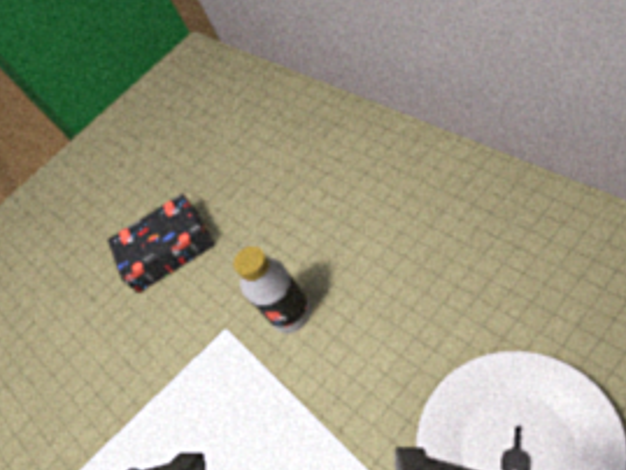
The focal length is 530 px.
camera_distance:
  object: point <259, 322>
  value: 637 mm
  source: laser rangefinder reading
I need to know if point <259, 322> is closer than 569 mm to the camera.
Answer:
no
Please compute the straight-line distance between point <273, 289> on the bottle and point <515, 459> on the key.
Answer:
As the crow flies, point <273, 289> on the bottle to point <515, 459> on the key is 285 mm.
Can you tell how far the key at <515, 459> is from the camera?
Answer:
The distance between the lens and the key at <515, 459> is 443 mm.
